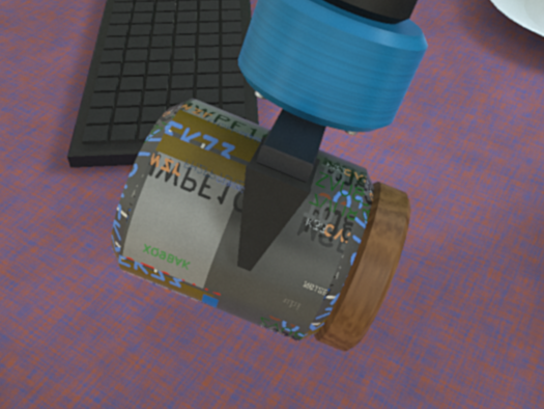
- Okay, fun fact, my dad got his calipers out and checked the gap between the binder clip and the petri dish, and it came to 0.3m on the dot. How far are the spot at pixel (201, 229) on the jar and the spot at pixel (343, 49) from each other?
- approx. 0.08m
